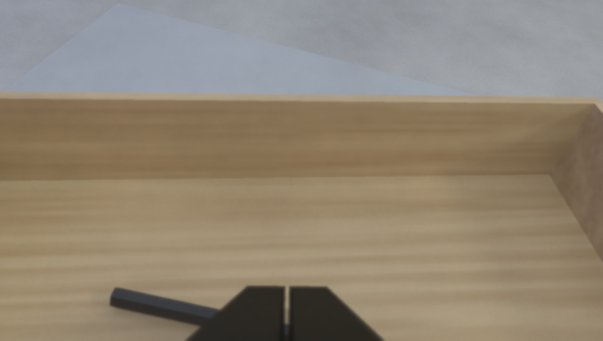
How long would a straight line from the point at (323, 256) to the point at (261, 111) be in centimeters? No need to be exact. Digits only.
4

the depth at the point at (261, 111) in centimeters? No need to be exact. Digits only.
13

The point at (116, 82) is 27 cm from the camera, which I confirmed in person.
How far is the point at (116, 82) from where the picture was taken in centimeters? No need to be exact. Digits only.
27

